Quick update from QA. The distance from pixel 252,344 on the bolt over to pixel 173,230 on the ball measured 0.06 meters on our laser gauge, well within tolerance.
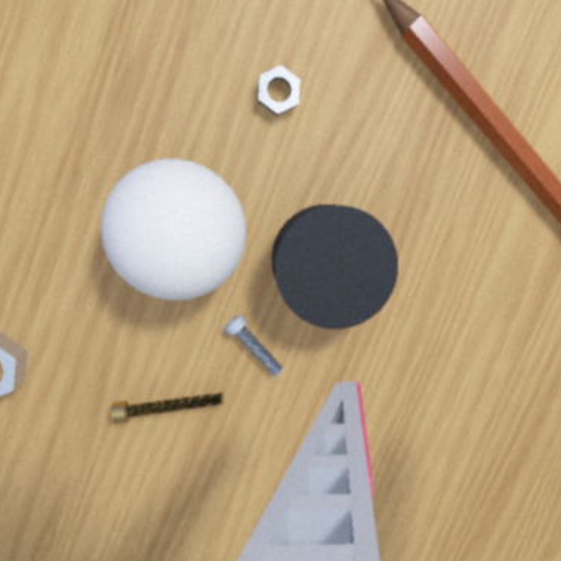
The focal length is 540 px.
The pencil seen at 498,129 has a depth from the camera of 0.181 meters.
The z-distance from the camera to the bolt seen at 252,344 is 0.191 meters.
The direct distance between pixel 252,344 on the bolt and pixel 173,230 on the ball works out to 0.06 meters.
